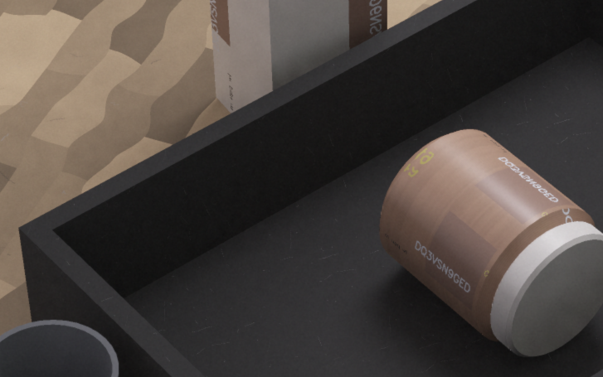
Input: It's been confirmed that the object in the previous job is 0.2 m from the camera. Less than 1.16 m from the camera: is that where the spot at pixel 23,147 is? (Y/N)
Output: N.
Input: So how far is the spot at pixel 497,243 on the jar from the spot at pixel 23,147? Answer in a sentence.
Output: The spot at pixel 497,243 on the jar and the spot at pixel 23,147 are 0.3 m apart.
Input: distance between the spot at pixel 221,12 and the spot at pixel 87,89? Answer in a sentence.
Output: A straight line from the spot at pixel 221,12 to the spot at pixel 87,89 would be 0.11 m long.
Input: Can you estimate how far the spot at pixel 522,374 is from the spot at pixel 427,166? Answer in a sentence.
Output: The segment joining the spot at pixel 427,166 and the spot at pixel 522,374 has a length of 0.11 m.
